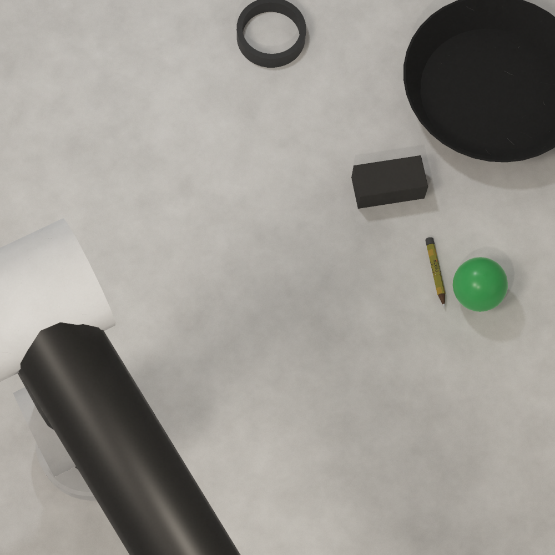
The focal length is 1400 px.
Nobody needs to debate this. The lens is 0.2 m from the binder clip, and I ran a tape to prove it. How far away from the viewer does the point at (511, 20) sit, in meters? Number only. 1.85
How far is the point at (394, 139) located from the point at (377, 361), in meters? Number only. 0.3
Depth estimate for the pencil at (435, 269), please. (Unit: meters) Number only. 1.74
